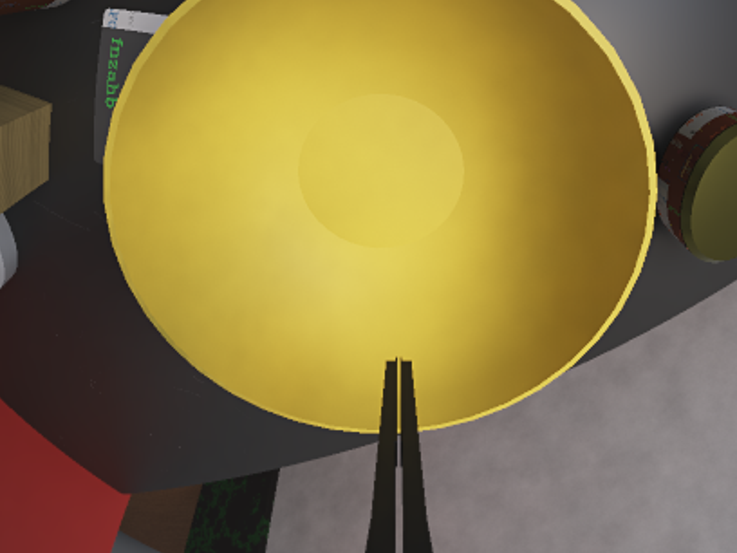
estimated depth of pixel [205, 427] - 336 mm
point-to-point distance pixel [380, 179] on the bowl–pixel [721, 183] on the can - 173 mm
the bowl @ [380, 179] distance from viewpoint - 194 mm
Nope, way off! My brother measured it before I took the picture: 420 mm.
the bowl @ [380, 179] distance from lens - 420 mm
